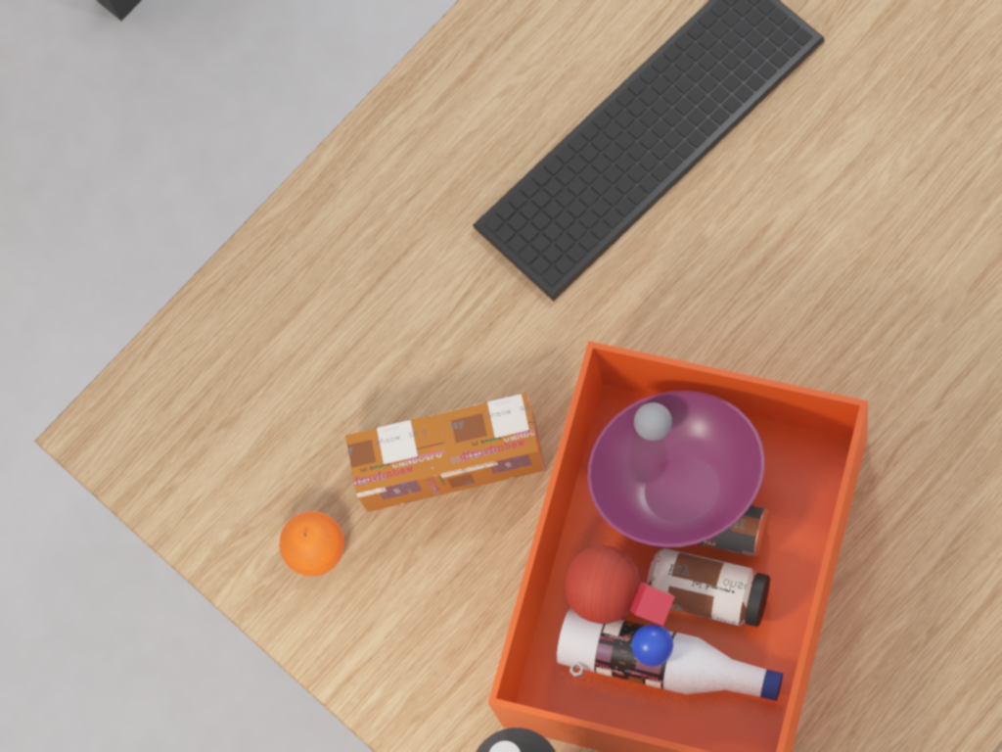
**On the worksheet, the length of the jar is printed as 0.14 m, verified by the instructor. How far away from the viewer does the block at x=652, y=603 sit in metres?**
about 2.94 m

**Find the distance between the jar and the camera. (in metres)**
about 2.99 m

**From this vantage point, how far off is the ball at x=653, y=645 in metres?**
about 2.93 m

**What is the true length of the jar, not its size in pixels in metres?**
0.14 m

